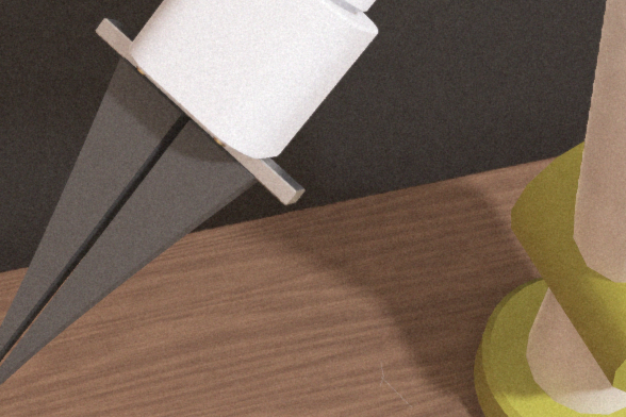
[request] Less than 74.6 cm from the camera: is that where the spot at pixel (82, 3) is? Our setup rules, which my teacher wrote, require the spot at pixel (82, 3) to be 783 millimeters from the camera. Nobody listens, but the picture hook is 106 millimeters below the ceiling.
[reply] yes
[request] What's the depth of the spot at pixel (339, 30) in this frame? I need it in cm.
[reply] 35.7 cm
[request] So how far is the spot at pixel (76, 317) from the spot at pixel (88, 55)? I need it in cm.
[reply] 30.2 cm
